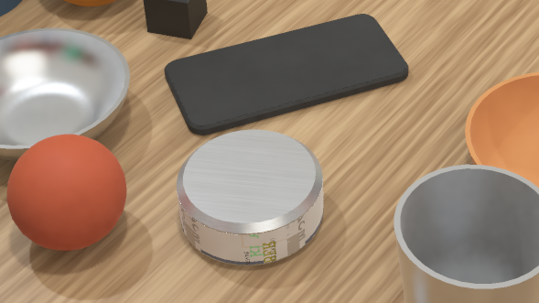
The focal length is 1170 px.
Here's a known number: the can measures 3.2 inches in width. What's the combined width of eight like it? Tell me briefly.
It works out to 25.6 inches.
